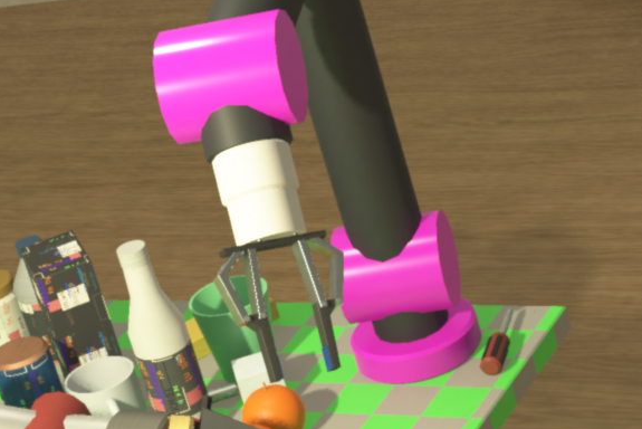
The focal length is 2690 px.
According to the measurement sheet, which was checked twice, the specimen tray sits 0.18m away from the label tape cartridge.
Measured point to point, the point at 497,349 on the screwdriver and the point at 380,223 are 0.18m apart.
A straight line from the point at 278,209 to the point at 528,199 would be 2.43m long.
